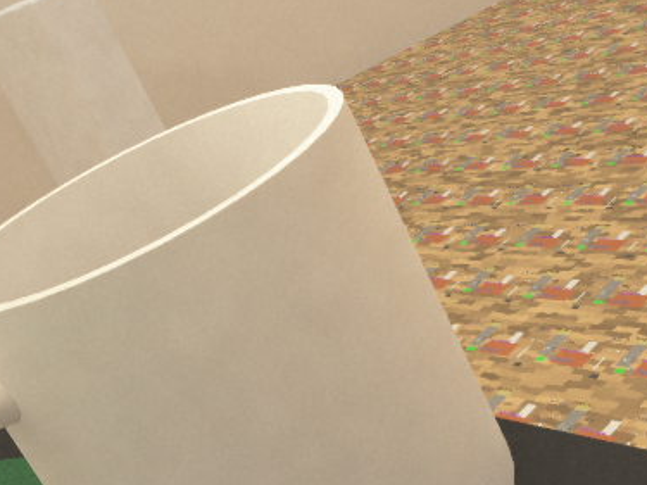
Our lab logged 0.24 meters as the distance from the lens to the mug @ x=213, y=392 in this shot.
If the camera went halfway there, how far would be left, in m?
0.12
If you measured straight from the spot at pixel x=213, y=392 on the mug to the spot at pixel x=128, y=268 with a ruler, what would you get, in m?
0.03
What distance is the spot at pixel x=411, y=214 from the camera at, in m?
3.11
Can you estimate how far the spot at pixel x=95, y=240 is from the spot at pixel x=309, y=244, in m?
0.11
